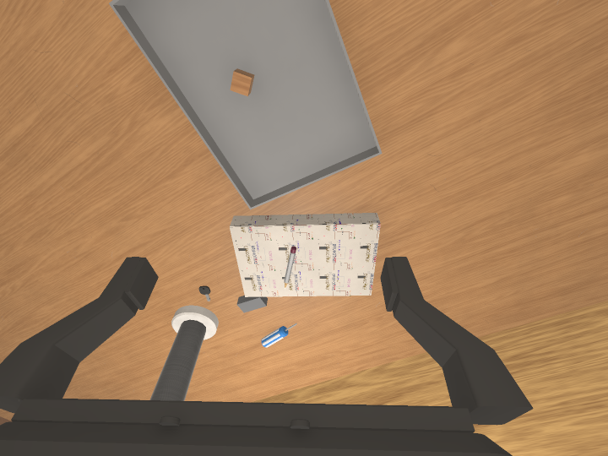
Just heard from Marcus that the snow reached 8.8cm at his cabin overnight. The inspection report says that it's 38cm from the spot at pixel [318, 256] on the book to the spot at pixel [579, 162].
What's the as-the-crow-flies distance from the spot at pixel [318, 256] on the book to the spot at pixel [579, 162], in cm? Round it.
38cm
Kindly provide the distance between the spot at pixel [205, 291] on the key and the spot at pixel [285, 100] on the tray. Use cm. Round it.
Roughly 37cm
